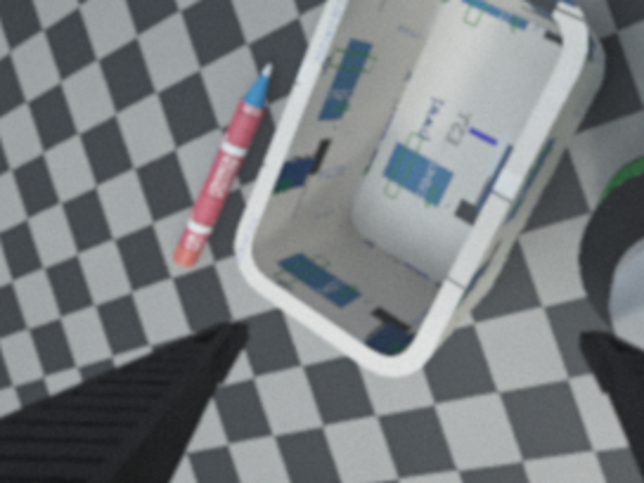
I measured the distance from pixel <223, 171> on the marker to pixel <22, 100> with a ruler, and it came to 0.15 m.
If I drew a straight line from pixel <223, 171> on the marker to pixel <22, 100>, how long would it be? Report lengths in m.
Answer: 0.15 m
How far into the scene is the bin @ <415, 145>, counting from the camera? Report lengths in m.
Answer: 0.23 m
